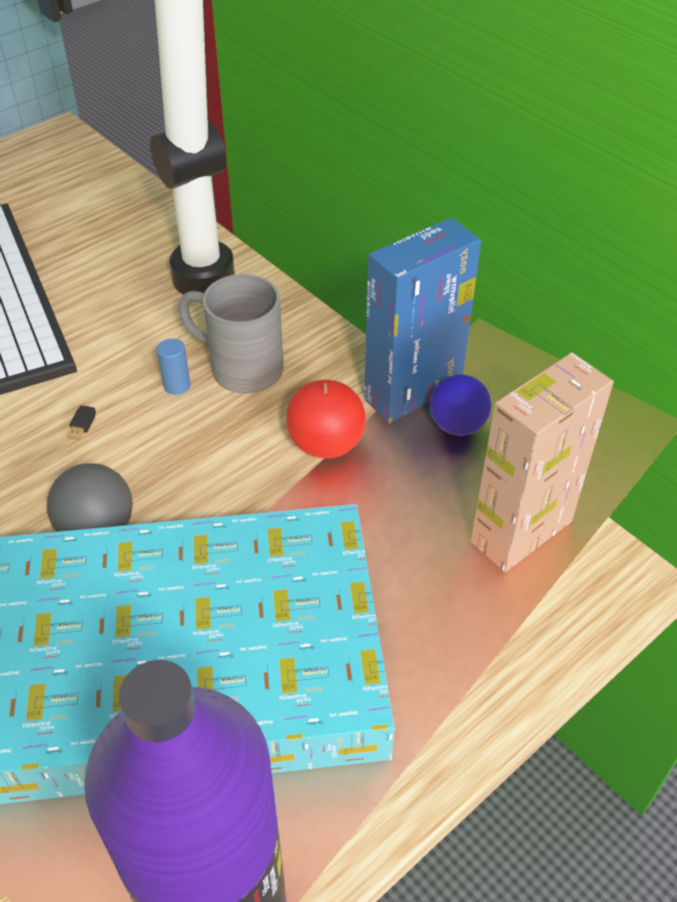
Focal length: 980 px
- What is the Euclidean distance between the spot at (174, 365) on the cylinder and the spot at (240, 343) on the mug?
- 6.9 cm
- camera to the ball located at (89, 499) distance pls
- 79 cm
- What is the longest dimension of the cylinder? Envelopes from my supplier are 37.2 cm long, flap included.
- 5.6 cm
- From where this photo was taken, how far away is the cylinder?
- 92.9 cm
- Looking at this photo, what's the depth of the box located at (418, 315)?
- 85.1 cm
